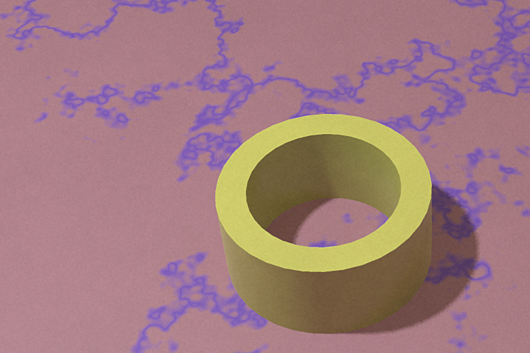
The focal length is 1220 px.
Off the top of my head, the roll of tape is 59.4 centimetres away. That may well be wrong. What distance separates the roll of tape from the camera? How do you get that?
Physical size ~ 10.1 cm
Edge pixels: (219, 223), (431, 223)
Size in pixels = 431 - 219 = 212 px
Distance = focal length * physical size / size in pixels = 1220 * 10.1 / 212 = 58.1 cm
